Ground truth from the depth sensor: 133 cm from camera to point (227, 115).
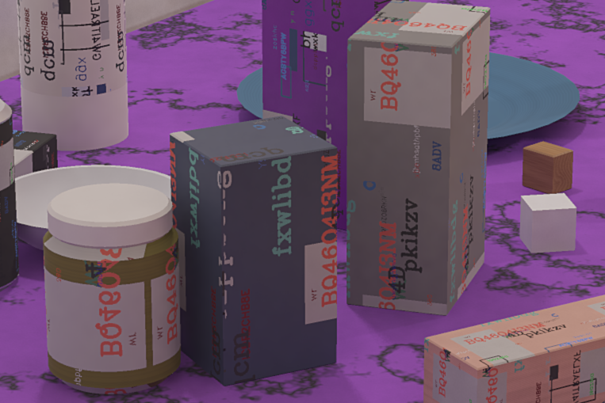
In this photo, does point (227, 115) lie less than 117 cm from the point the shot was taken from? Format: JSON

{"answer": false}

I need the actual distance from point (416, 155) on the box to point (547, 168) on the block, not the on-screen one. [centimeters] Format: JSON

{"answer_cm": 19}

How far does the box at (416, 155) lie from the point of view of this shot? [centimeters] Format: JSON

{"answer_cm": 102}

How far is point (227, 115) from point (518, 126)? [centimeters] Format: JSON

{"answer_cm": 17}

